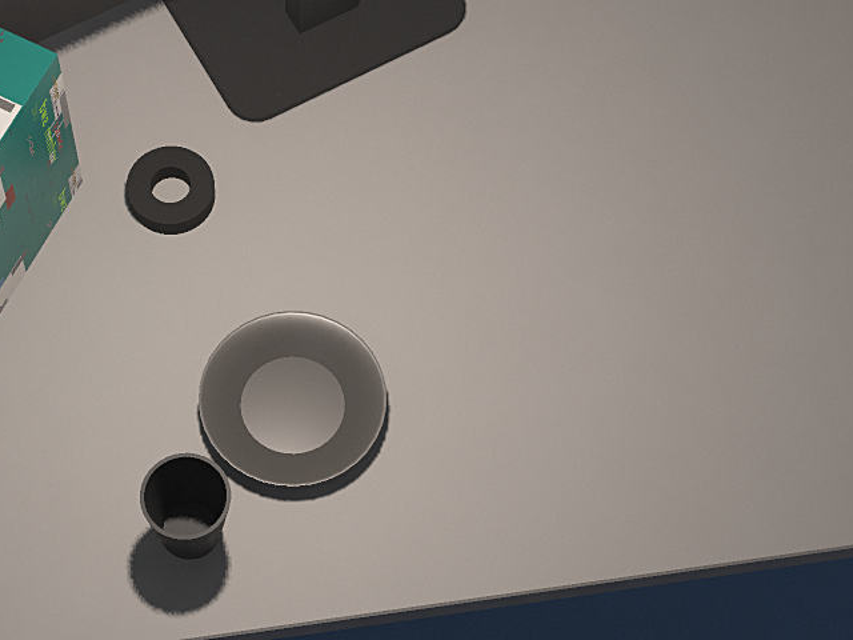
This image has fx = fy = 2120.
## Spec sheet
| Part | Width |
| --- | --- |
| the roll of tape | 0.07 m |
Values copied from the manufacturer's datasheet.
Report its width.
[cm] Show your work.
Actual span = 7.0 cm (from the question)
There's nothing to calculate: the width is 7.0 cm.
